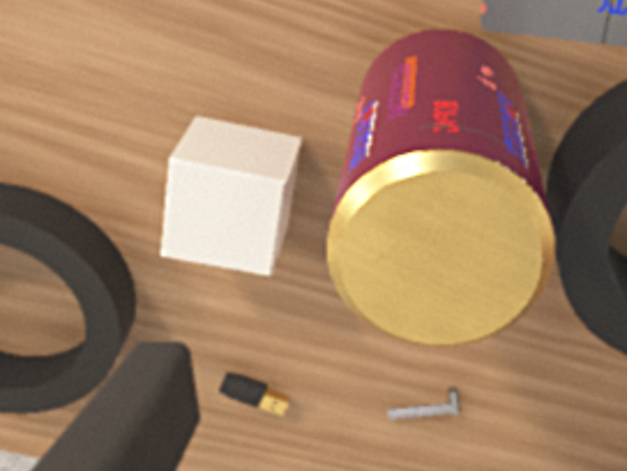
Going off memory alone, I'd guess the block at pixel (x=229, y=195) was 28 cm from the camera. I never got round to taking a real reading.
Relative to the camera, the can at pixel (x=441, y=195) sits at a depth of 24.2 cm.
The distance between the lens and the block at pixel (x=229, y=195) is 34.2 cm.
